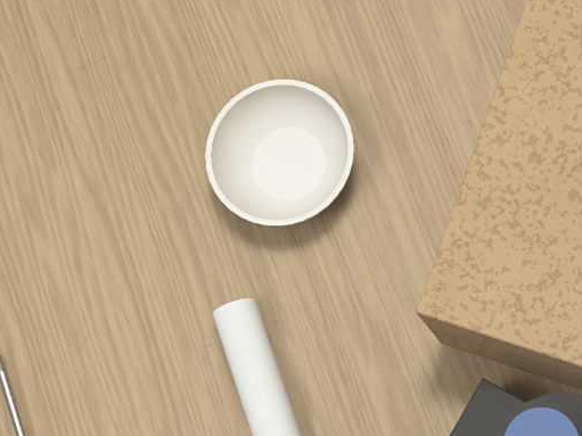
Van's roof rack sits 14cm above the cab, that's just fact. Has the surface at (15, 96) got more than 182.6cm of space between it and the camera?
no
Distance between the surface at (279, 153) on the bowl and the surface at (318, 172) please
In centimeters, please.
I'd say 2.5cm.
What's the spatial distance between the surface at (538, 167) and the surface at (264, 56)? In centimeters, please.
I get 21.1cm.
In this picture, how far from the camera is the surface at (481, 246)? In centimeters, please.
108.2cm or so.
